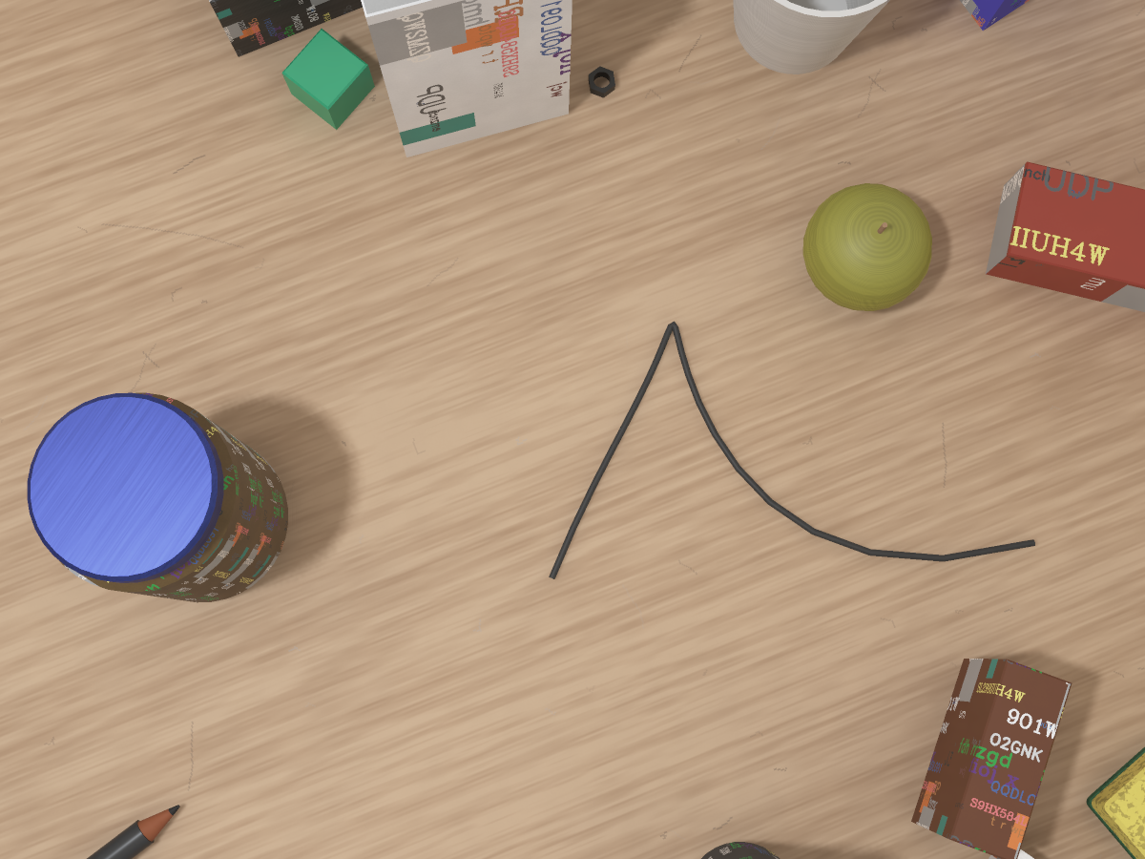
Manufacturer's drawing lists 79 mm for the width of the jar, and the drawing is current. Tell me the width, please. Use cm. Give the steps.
Physical size = 7.9 cm (given)
So the width is 7.9 cm.
